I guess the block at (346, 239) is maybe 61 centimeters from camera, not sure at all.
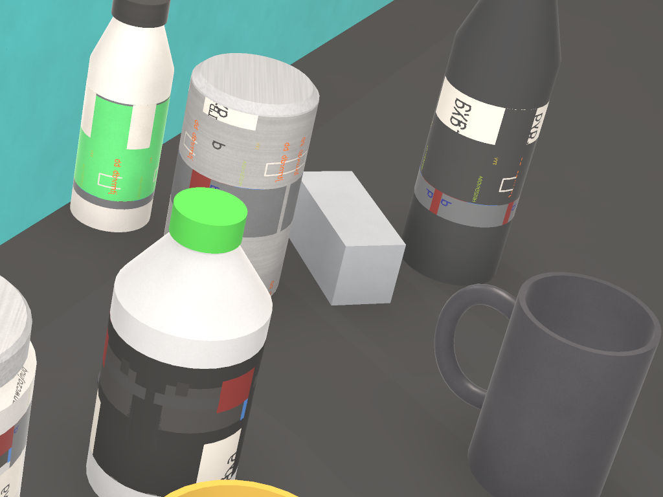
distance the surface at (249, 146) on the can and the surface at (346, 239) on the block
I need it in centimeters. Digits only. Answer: 9.3
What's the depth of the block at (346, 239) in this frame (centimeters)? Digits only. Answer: 80.1
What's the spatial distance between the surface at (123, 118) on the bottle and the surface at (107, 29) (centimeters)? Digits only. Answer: 4.8
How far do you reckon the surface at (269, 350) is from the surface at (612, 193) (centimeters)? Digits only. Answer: 34
